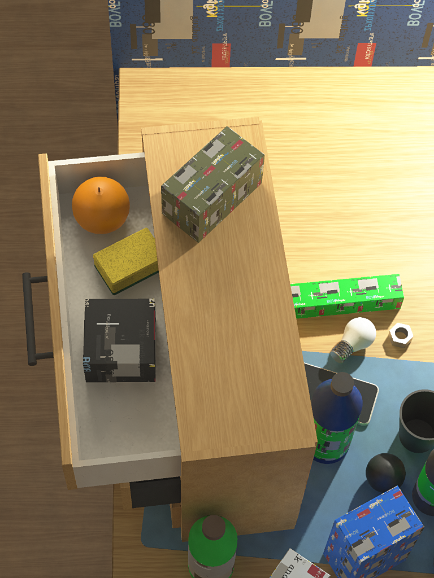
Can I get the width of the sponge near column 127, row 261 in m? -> approximately 0.08 meters
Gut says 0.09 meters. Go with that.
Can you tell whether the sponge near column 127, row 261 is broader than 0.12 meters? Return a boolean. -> false
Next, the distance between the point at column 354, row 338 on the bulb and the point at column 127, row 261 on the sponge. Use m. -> approximately 0.4 meters
